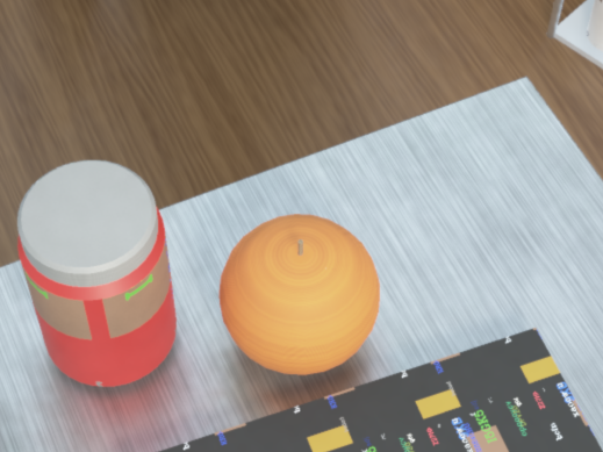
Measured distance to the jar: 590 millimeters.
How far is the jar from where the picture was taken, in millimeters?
590 millimeters
